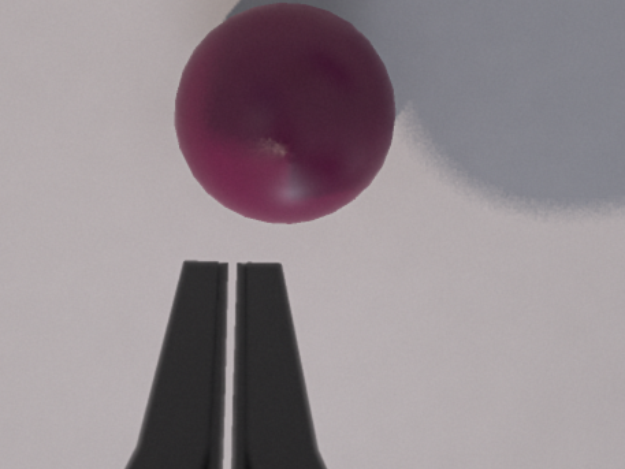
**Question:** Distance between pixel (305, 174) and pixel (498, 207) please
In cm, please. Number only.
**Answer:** 6.6

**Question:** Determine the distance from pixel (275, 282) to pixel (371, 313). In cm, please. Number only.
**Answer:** 11.2

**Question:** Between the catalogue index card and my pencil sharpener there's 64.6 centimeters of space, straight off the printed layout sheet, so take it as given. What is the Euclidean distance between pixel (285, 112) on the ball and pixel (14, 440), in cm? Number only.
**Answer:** 12.5

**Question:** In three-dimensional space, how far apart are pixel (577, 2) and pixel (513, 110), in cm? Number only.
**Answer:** 2.4

